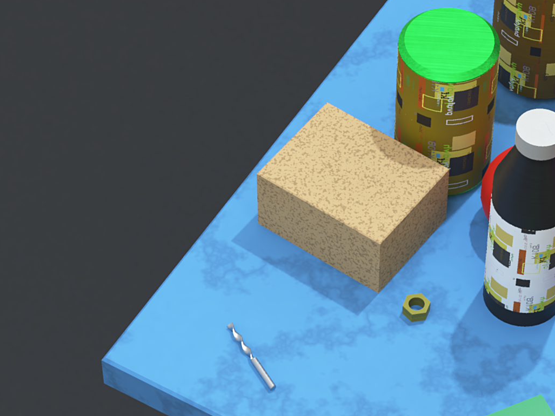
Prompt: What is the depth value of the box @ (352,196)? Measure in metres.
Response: Approximately 1.57 metres.

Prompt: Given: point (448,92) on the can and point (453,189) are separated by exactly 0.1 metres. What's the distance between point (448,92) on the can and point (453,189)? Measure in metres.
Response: It's 0.1 metres.

